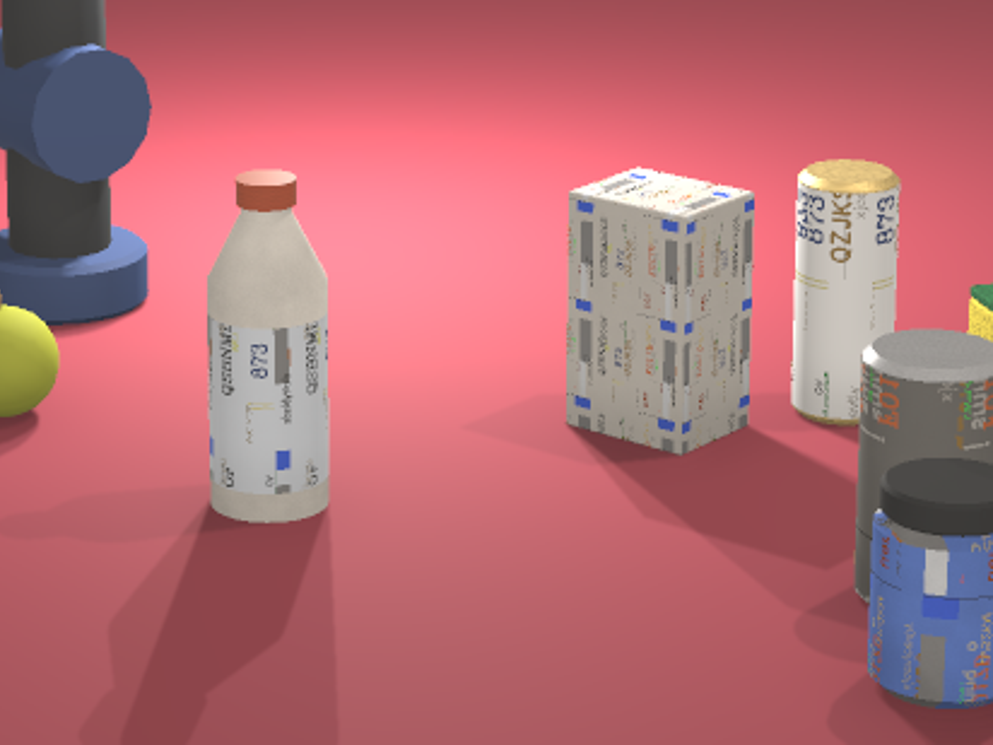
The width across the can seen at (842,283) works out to 0.05 m.
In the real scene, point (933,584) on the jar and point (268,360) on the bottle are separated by 0.37 m, point to point.
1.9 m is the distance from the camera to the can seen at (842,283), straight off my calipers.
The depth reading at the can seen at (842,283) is 1.9 m.
